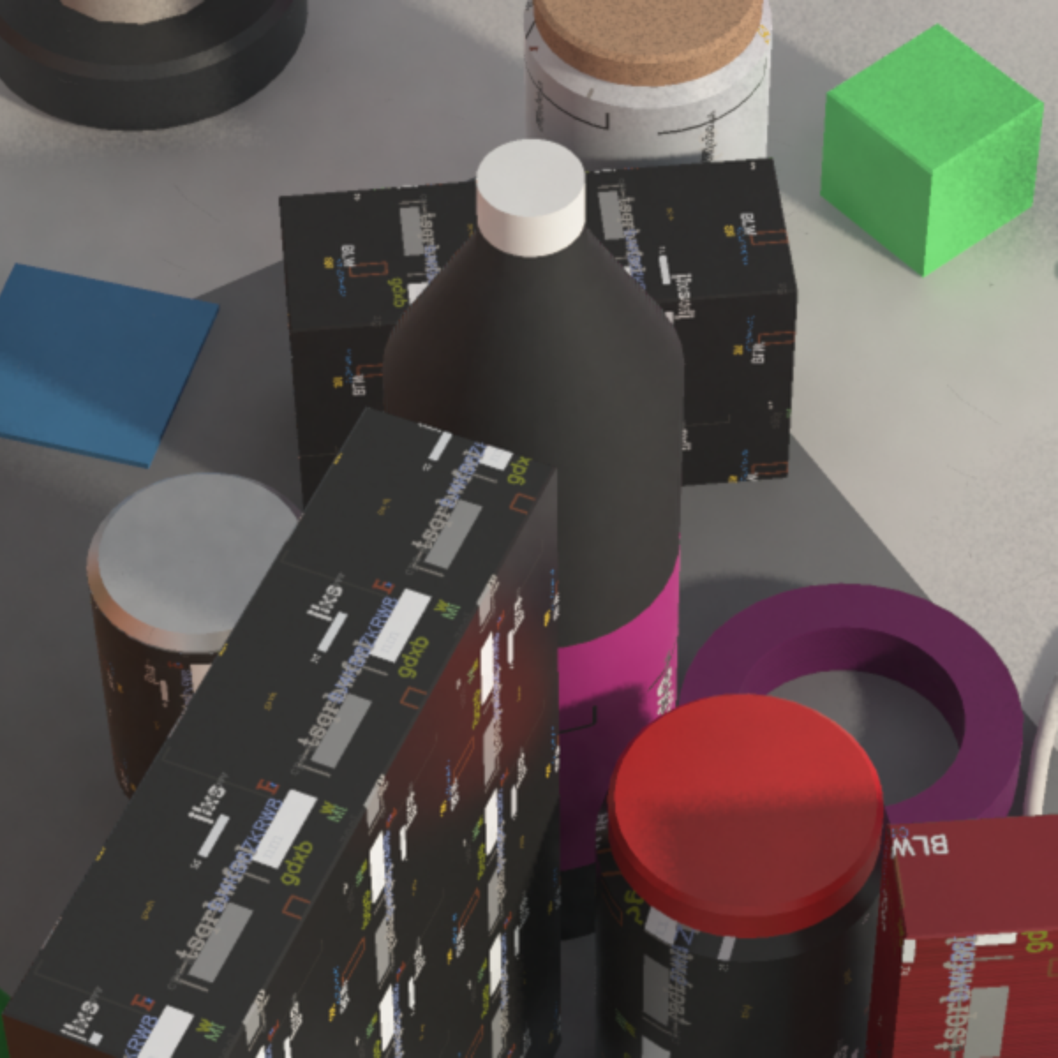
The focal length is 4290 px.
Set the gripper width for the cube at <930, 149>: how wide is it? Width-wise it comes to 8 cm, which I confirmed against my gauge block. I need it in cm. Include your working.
Actual size ≈ 8.0 cm (from the question)
So the width is 8.0 cm.
